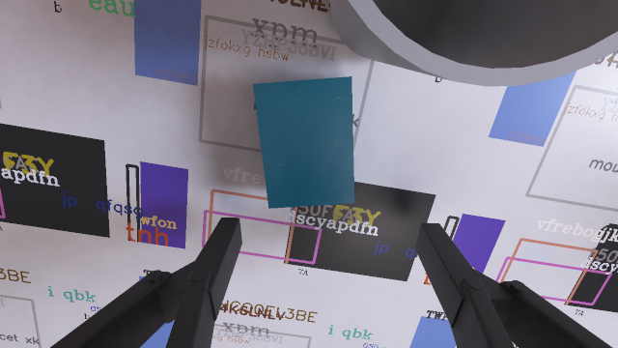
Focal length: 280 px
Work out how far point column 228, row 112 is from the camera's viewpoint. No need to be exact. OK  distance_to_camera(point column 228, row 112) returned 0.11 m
0.11 m
